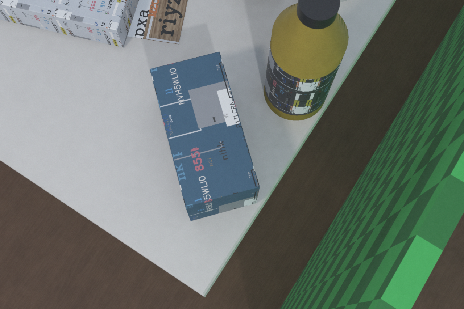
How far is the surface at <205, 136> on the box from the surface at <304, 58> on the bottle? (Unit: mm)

107 millimeters.

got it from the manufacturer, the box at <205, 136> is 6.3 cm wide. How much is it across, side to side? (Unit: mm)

63 millimeters.

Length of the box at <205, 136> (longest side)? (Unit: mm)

140 millimeters.

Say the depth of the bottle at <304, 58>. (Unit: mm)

458 millimeters.

